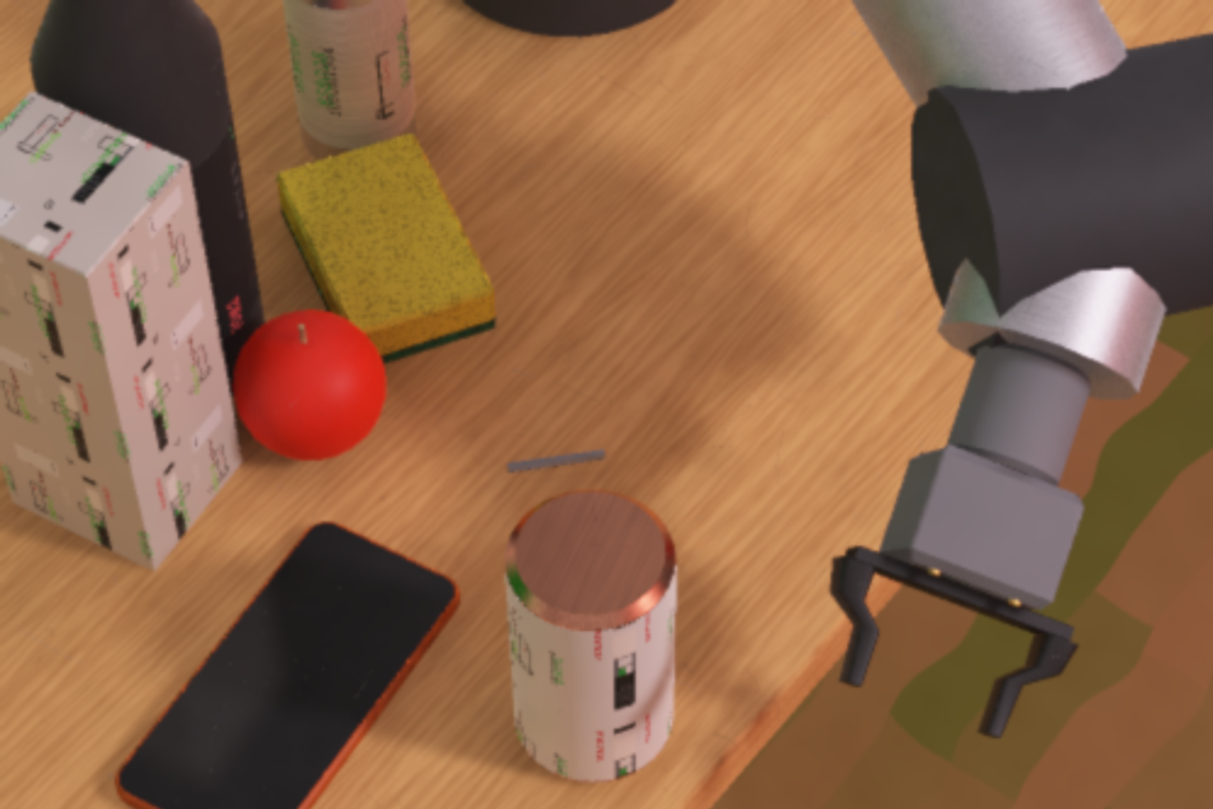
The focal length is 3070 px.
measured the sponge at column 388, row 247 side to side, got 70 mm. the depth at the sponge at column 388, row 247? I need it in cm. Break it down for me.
Real size = 7.0 cm (as stated)
Edges: (315, 284), (455, 217)
Size in the image = √((455 - 315)² + (284 - 217)²) = 155 px
Depth = focal length · real size / size in the image = 3070 · 7.0 / 155 = 138.6 cm
